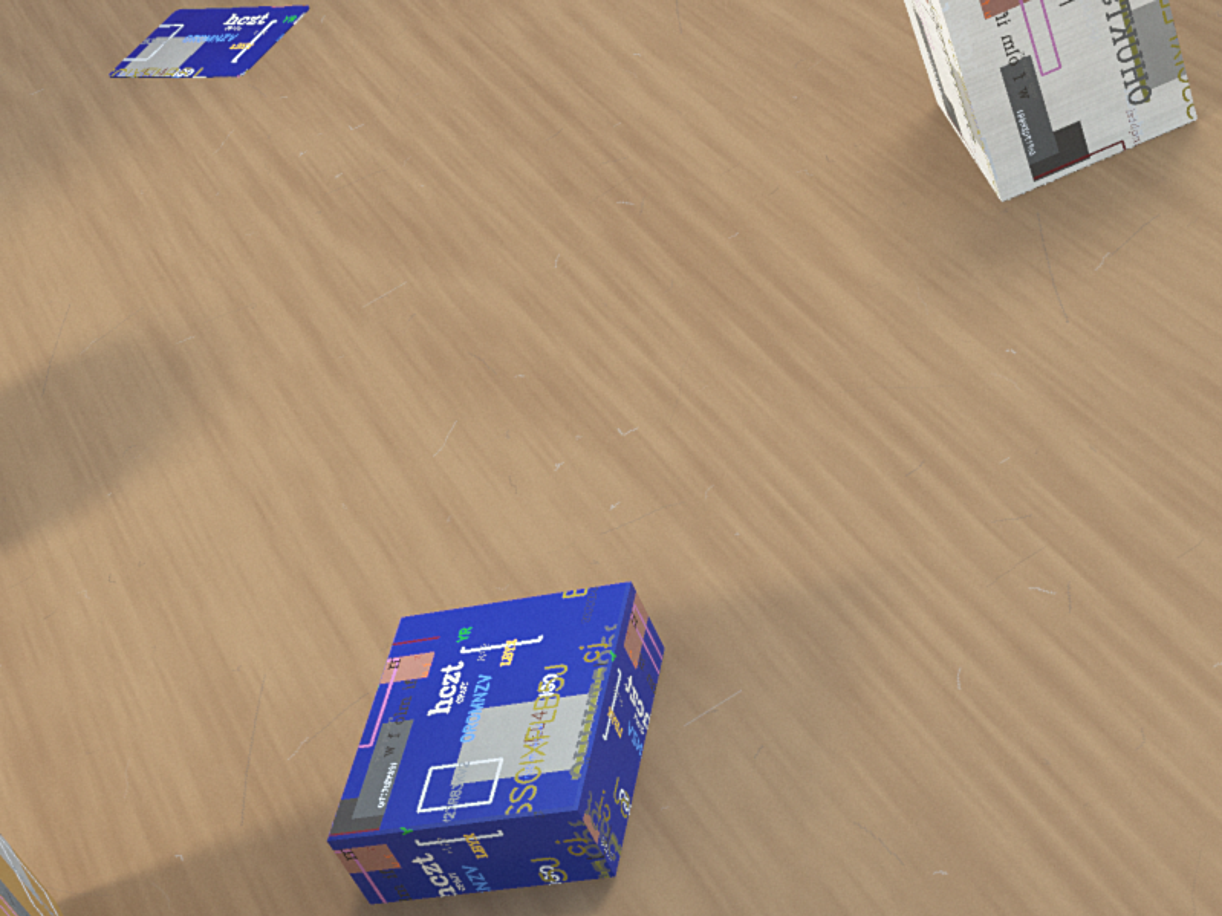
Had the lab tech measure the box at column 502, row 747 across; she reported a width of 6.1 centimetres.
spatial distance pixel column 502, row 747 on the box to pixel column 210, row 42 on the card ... 44.4 centimetres
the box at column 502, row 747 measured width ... 6.1 centimetres
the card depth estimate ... 82.6 centimetres
